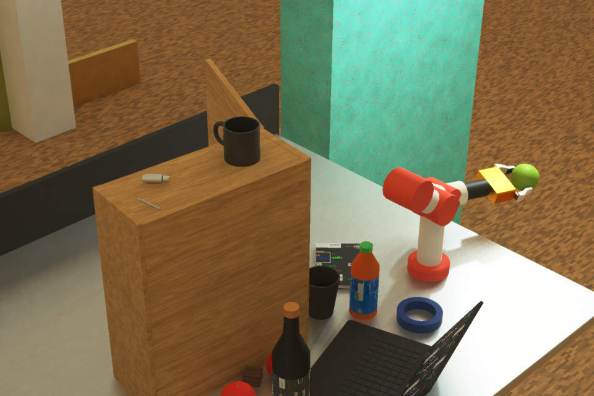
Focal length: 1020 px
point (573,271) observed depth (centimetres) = 397
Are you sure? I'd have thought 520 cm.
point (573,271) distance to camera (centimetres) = 397
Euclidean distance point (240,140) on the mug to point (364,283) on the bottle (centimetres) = 52
